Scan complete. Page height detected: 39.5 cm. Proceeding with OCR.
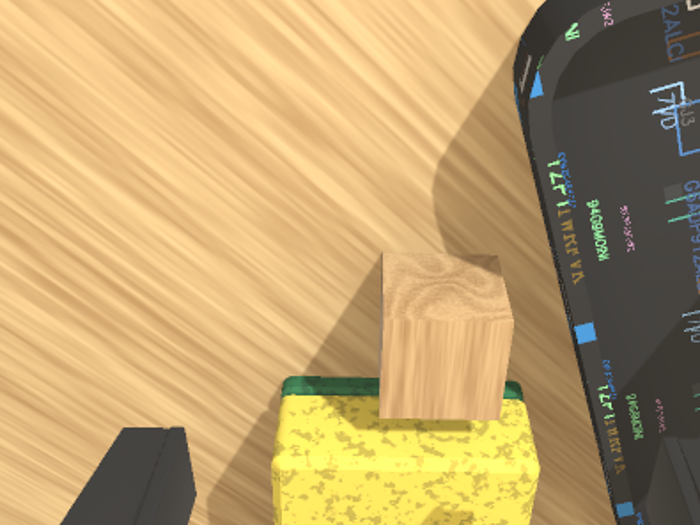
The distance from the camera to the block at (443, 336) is 16.3 cm.
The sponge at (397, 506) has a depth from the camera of 18.3 cm.
